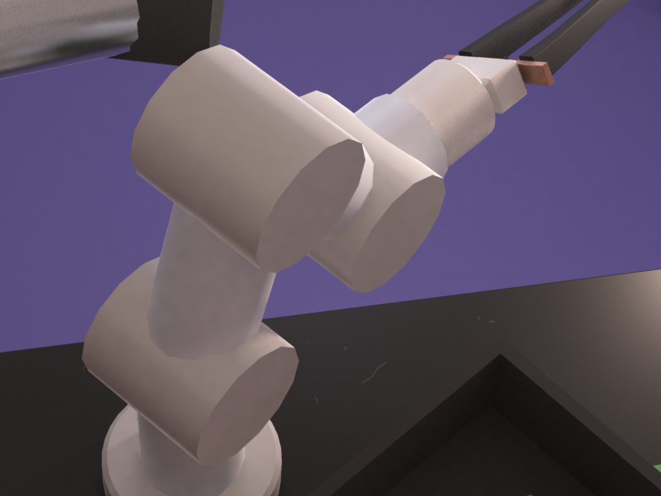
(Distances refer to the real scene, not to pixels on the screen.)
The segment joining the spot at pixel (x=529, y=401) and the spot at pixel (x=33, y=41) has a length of 46 cm.
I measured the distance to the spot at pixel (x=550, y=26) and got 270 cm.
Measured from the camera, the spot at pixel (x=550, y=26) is 270 cm away.
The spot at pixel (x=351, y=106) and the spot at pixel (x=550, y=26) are 29 cm apart.
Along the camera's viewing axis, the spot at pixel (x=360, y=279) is 148 cm out.
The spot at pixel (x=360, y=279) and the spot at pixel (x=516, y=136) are 114 cm apart.
